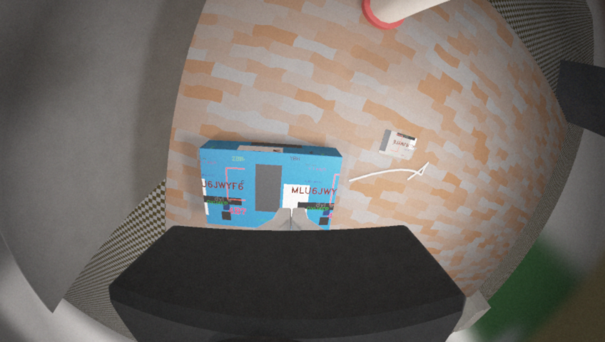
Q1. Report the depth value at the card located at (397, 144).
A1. 44.9 cm, roughly.

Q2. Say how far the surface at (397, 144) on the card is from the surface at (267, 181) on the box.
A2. Somewhere around 28.8 cm.

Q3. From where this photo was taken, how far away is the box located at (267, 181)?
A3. Depth: 39.6 cm.

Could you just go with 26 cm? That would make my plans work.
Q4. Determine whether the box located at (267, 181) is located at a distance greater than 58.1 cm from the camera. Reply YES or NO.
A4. NO

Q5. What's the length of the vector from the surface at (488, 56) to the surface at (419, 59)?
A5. About 24.8 cm.

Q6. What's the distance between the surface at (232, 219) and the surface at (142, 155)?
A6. About 59.2 cm.

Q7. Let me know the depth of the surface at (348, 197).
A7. Close to 49 cm.

